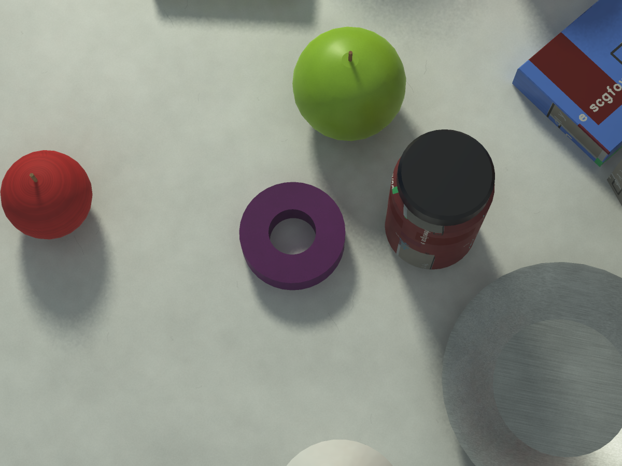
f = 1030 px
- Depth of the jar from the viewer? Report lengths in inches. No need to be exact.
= 24
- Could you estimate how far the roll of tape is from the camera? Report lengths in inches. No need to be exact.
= 27
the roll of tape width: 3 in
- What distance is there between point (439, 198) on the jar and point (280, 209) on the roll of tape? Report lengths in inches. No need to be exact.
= 6
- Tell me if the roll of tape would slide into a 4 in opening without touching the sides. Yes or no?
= yes
